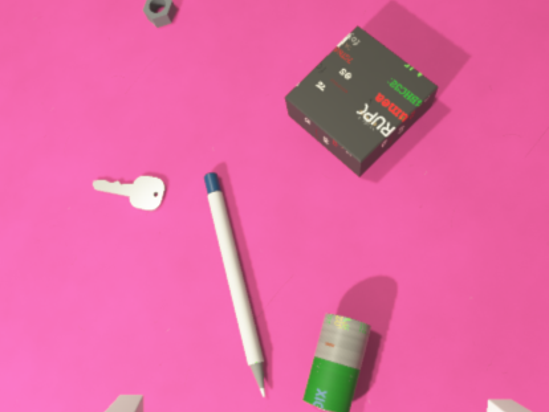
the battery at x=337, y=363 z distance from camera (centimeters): 26.8
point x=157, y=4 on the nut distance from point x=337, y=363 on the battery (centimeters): 27.8
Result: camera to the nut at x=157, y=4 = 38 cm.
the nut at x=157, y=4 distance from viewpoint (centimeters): 38
